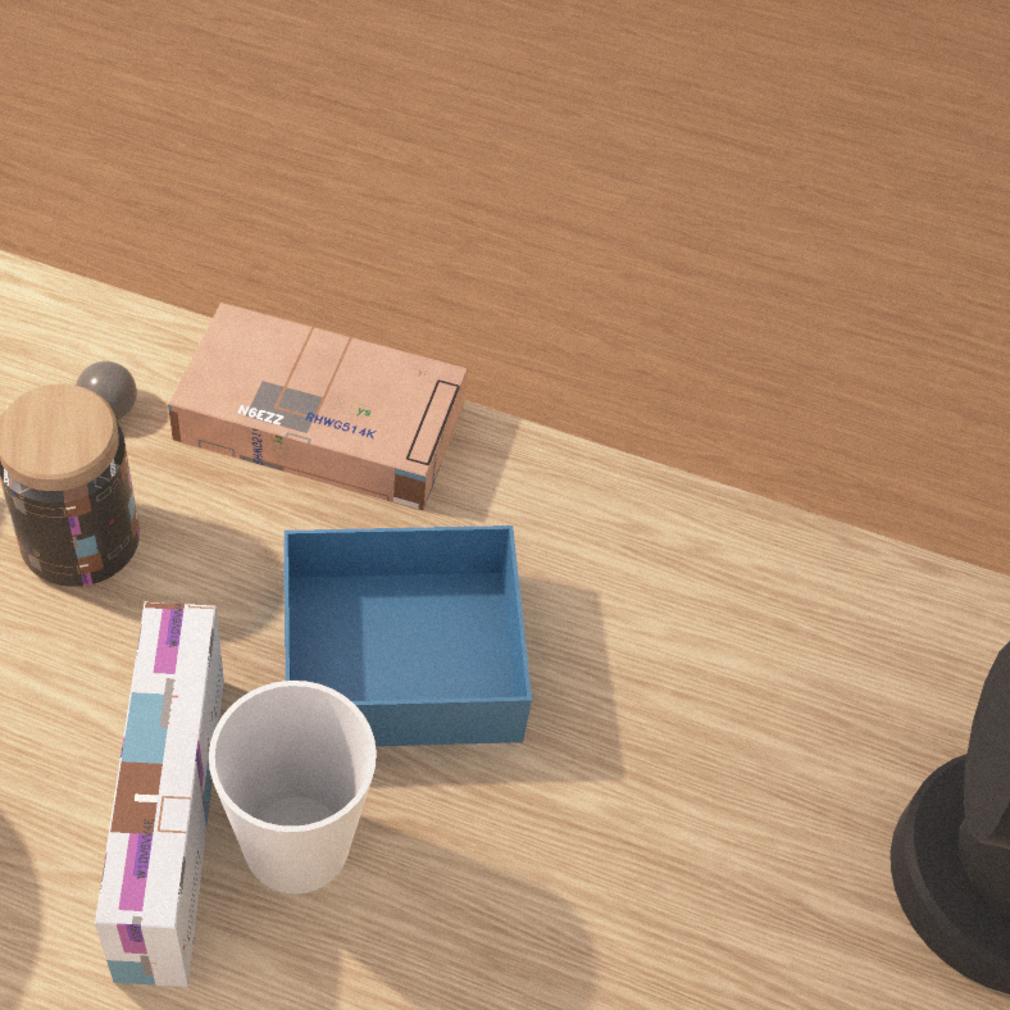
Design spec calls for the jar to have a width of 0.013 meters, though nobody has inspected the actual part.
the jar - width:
0.071 meters
